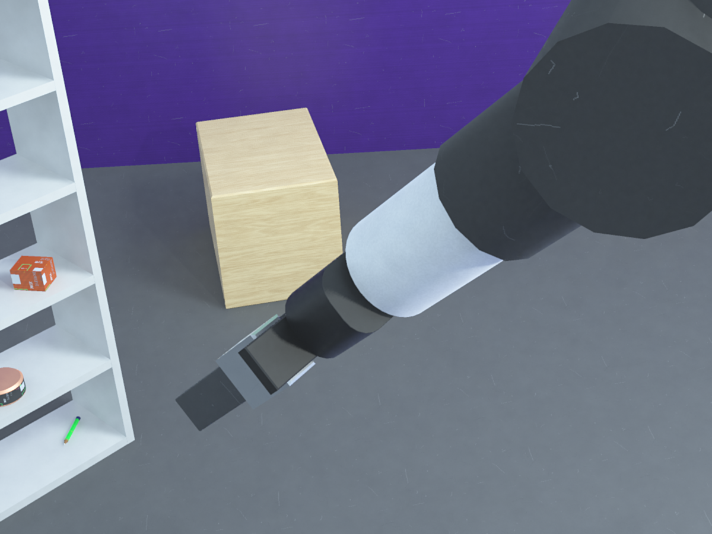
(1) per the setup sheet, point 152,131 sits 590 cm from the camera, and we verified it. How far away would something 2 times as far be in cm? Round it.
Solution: 1180
